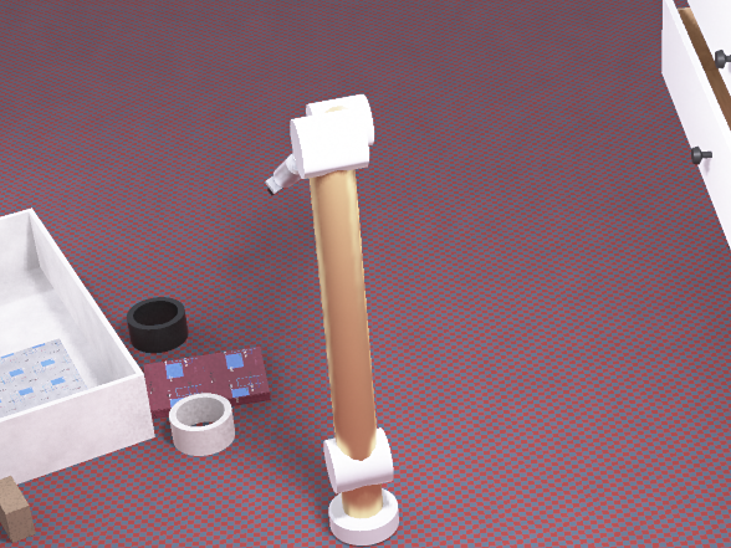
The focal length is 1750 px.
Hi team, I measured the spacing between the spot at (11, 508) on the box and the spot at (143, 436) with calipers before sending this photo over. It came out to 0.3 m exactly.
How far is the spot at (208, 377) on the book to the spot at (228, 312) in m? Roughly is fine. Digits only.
0.2
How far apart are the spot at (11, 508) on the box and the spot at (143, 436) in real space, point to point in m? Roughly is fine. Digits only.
0.3
